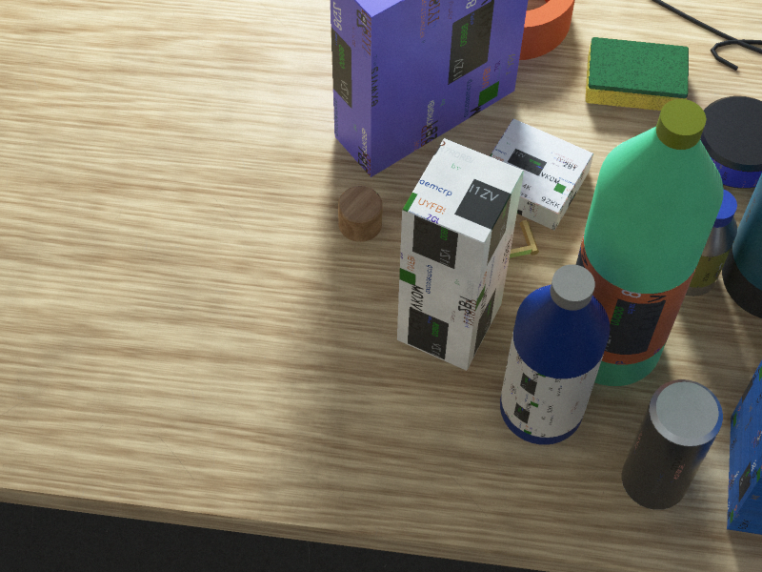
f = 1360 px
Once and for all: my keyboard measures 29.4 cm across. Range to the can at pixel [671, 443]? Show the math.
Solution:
Actual span ≈ 5.0 cm
Opposite edges: (639, 429), (702, 460)
Span in pixels = √((702 − 639)² + (460 − 429)²) = 70 px
Distance from the camera = focal length × actual span ÷ span in pixels = 1360 × 5.0 ÷ 70 = 97.1 cm
